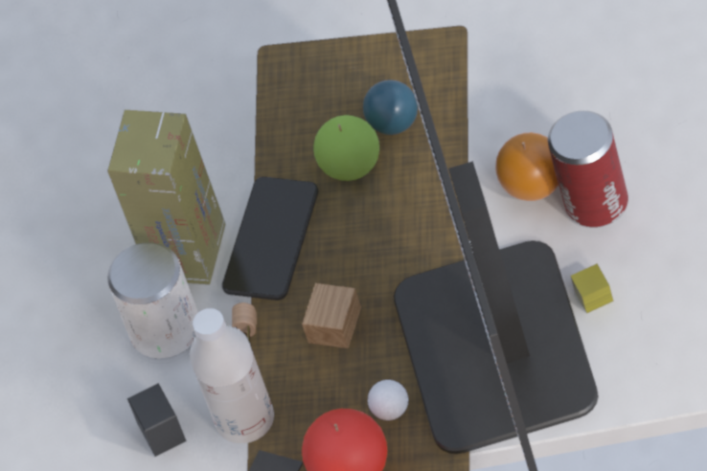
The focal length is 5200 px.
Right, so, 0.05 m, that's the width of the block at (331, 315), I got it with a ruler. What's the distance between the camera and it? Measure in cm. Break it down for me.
Actual span = 5.0 cm (from the question)
Endpoints: (308, 308), (355, 322)
Span in the image = √((355 − 308)² + (322 − 308)²) = 49 px
Depth = focal length × actual span / span in the image = 5200 × 5.0 / 49 = 530.6 cm
